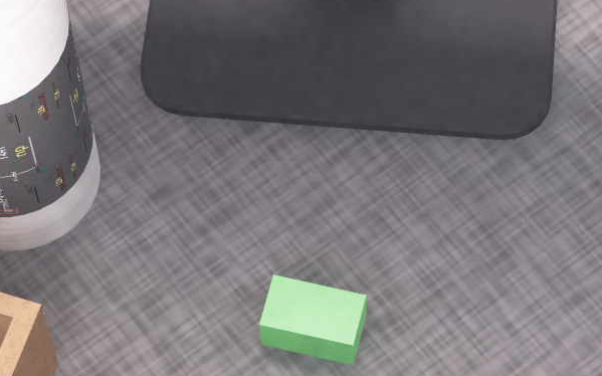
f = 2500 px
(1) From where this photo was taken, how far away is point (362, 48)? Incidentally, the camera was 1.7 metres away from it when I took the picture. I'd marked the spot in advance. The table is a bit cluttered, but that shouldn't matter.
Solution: 1.7 metres.
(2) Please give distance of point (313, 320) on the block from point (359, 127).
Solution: Around 0.16 metres.
